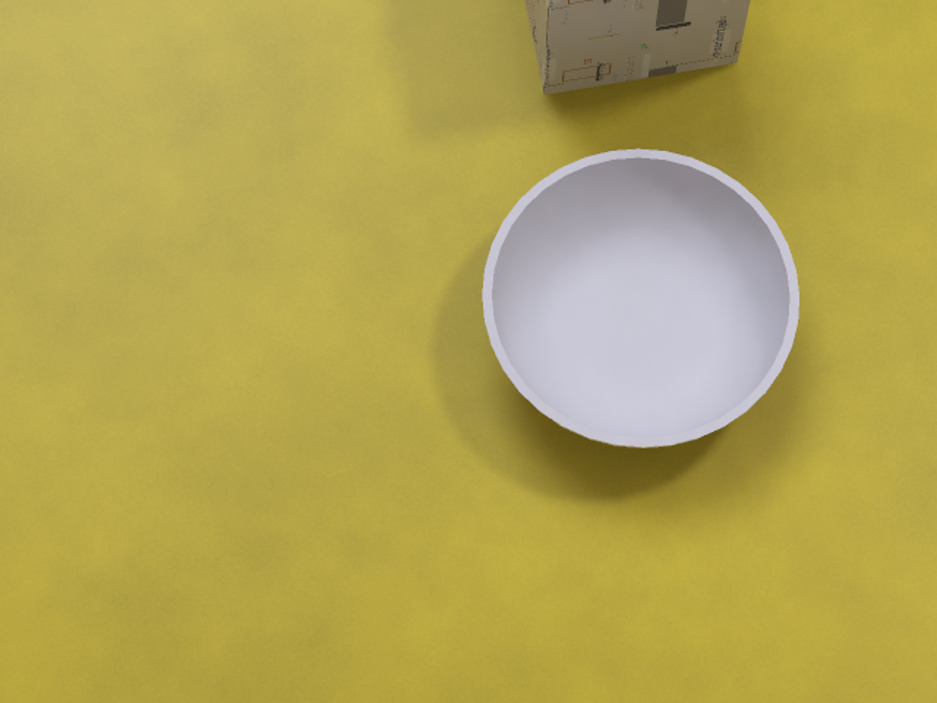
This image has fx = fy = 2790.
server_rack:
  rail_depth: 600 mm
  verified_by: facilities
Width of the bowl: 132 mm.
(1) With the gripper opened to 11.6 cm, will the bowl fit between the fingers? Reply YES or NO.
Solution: NO
